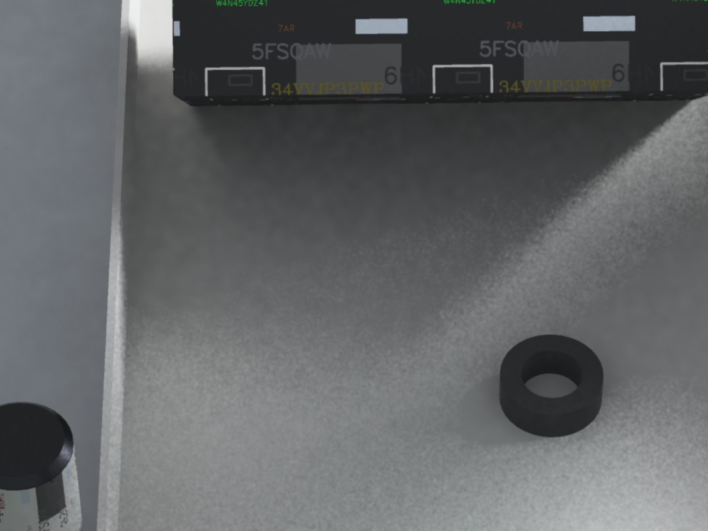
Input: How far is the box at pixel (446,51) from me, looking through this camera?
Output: 1.86m.
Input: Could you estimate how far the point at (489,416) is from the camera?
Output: 1.89m.
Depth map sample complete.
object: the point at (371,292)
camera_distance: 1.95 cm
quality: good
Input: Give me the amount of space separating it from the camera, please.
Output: Roughly 1.95m. The 1.95 cm figure must have the wrong number or unit.
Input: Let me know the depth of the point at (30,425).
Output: 1.72m.
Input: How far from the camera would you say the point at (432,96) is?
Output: 1.91m.
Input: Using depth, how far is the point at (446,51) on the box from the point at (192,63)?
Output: 0.13m.
